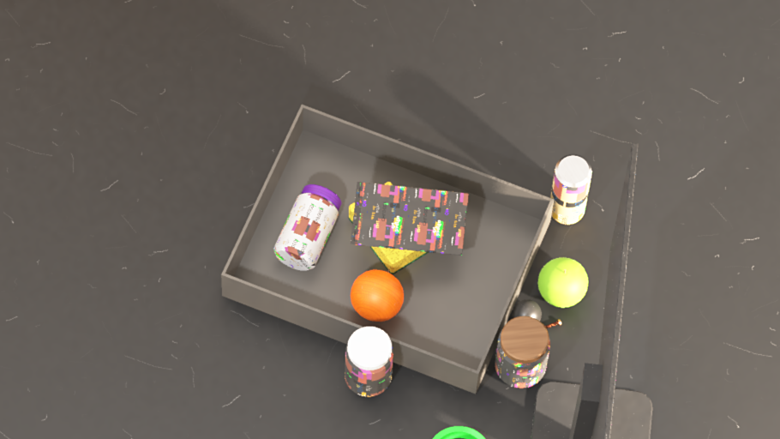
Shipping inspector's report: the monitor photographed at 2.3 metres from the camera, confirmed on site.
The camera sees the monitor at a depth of 2.3 metres.
